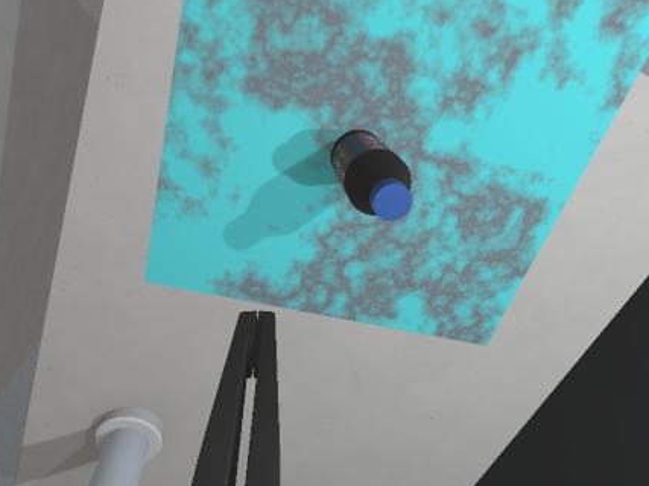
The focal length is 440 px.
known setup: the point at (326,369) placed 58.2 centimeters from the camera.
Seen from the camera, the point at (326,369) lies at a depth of 58.2 centimeters.
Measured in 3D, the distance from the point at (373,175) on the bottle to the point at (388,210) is 3.3 centimeters.
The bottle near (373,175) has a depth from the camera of 34.9 centimeters.
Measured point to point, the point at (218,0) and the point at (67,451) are 61.4 centimeters apart.
